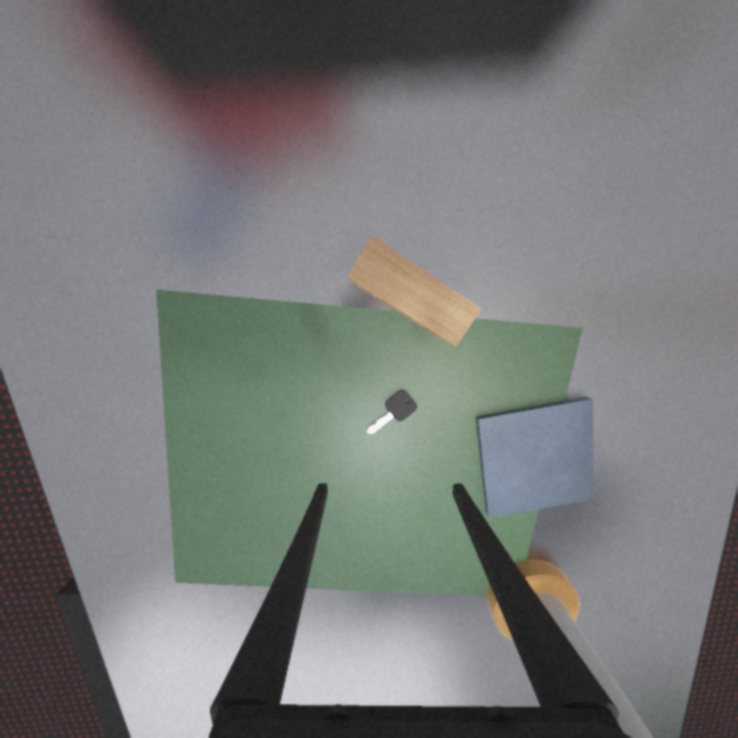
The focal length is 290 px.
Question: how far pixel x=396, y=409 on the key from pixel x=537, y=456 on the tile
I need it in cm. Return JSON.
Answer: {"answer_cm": 14.2}

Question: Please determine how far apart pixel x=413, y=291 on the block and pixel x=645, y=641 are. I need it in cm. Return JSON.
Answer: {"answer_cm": 48.9}

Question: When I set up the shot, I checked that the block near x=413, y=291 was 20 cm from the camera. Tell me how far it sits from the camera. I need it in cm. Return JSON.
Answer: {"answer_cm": 20}

